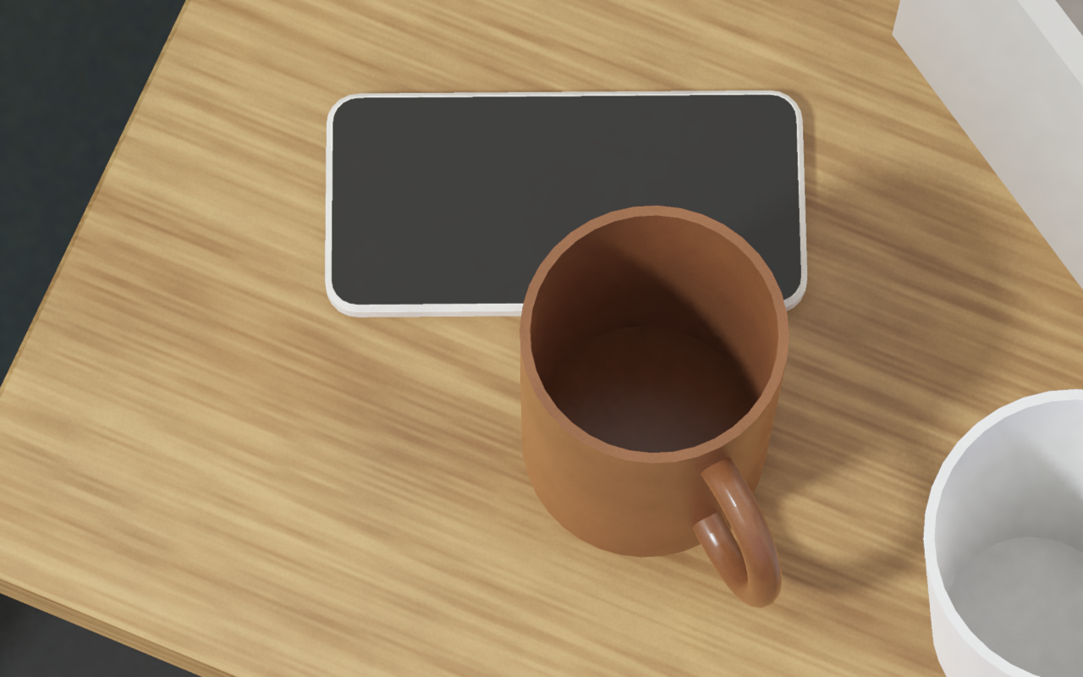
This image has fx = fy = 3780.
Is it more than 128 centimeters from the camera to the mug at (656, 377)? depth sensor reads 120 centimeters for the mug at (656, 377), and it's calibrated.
Nope.

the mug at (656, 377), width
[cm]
8 centimeters.

